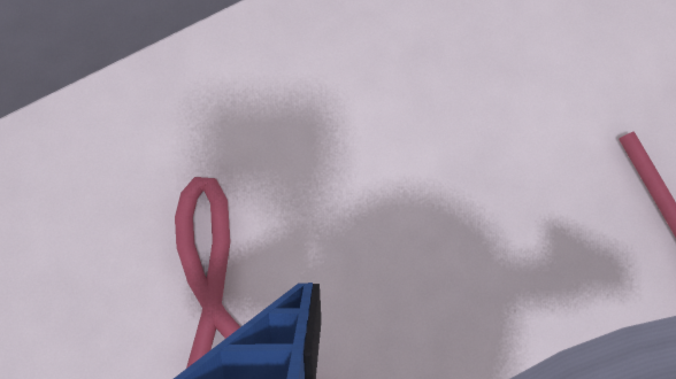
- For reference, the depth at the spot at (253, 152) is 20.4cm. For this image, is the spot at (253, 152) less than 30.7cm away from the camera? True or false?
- true
